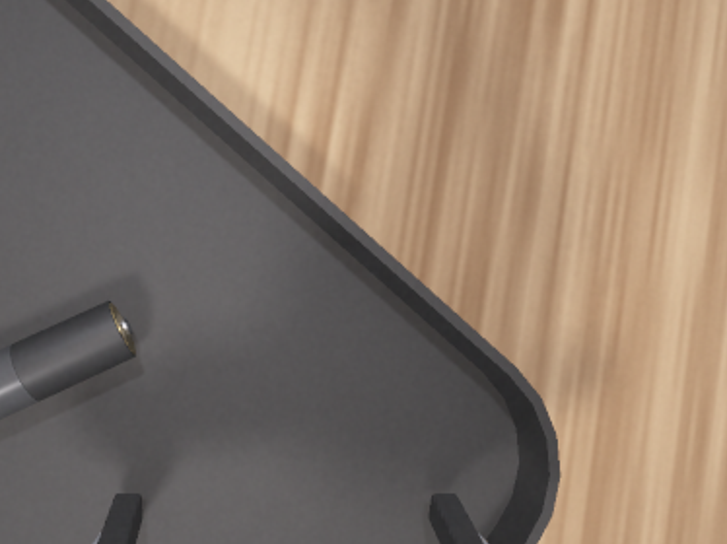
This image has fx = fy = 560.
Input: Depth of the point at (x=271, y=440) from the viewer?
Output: It's about 5.2 inches away.
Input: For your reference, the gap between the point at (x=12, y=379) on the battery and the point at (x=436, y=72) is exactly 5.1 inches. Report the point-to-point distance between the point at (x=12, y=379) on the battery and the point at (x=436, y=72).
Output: I'll go with the given 5.1 inches.
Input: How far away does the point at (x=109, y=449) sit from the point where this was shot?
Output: 4.8 inches from the camera.
